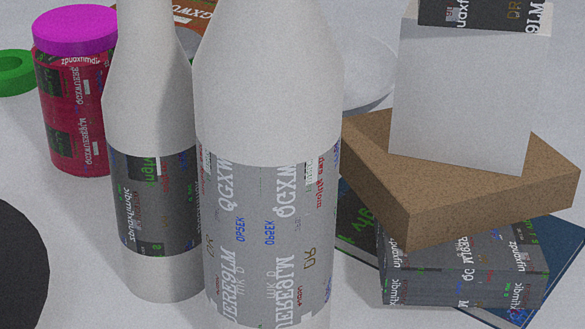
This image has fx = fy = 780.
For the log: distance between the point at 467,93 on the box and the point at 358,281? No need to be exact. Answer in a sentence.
The direct distance between the point at 467,93 on the box and the point at 358,281 works out to 0.15 meters.
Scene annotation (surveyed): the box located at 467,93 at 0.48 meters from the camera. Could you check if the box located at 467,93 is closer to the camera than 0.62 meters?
Yes.
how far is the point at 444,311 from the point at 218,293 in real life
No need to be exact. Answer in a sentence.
The straight-line distance between the point at 218,293 and the point at 444,311 is 0.16 meters.
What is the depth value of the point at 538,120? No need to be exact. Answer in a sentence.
Seen from the camera, the point at 538,120 lies at a depth of 0.71 meters.
